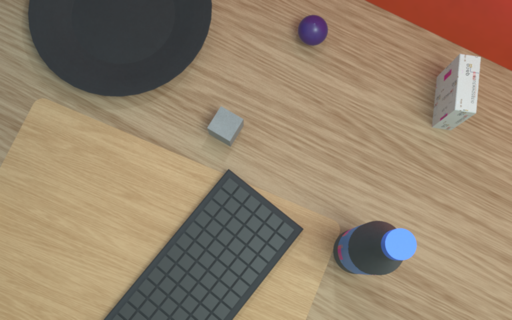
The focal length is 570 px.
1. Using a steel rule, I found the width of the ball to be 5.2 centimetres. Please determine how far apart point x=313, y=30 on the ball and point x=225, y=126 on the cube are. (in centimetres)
I get 22.6 centimetres.
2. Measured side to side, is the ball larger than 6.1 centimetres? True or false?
false
